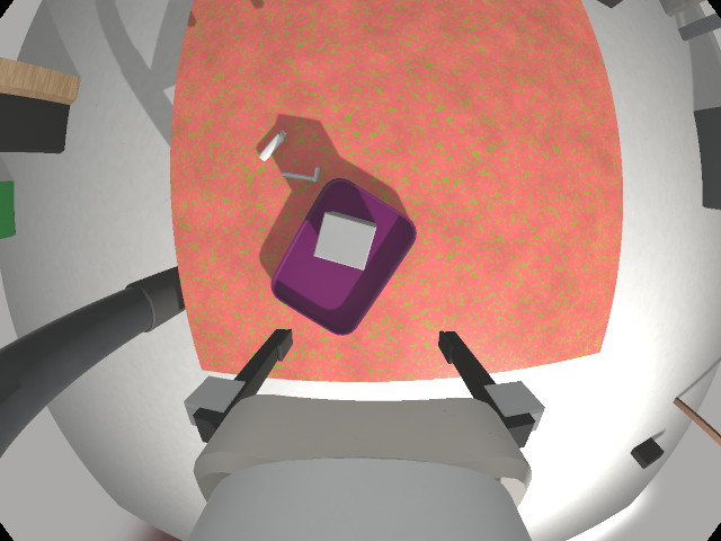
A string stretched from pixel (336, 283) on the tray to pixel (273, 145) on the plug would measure 192 mm.
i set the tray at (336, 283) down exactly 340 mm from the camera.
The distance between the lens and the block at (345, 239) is 263 mm.
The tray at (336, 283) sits 340 mm from the camera.
